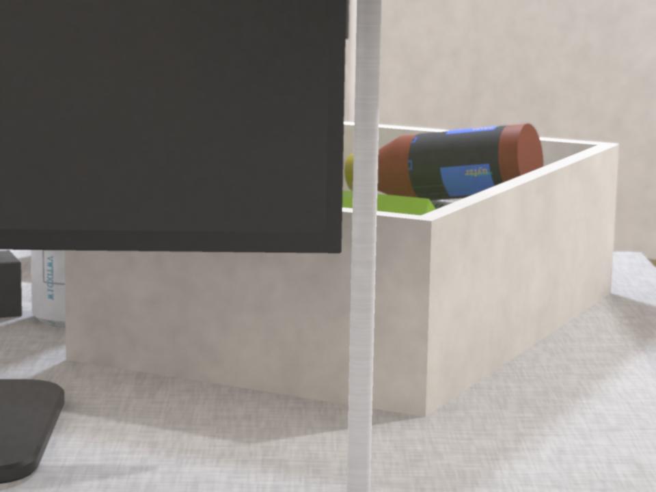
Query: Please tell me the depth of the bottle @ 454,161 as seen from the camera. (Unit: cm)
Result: 125.8 cm.
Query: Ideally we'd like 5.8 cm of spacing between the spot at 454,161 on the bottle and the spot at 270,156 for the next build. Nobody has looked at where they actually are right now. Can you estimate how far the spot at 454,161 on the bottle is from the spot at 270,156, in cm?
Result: 34.3 cm.
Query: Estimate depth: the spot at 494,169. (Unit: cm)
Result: 124.4 cm.
